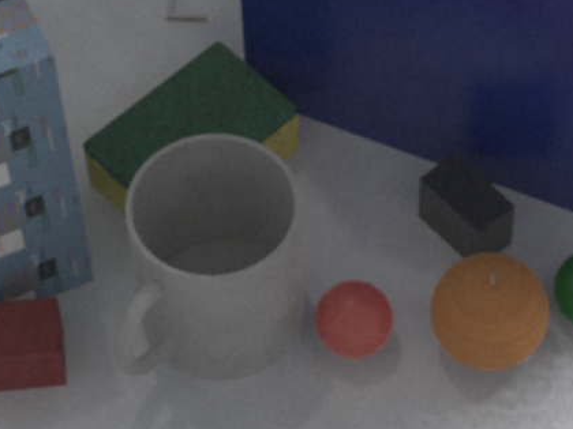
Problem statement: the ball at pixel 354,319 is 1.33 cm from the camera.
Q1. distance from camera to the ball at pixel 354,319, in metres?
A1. It looks closer to 1.33m, so I'd double-check that 1.33 cm.

